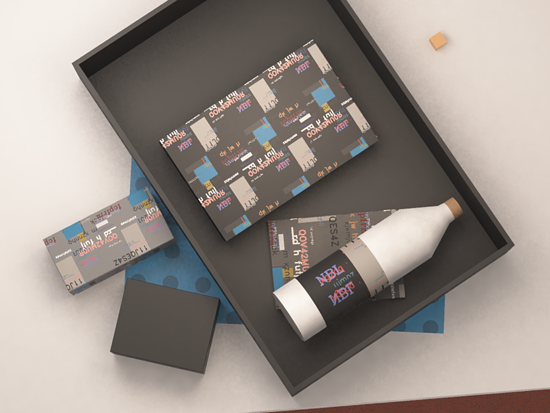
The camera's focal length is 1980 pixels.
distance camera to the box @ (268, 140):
3.03 meters
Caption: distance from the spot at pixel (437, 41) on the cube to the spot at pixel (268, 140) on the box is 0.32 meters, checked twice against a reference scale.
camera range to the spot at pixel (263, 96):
3.08 meters
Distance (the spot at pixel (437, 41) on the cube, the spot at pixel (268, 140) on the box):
0.32 meters
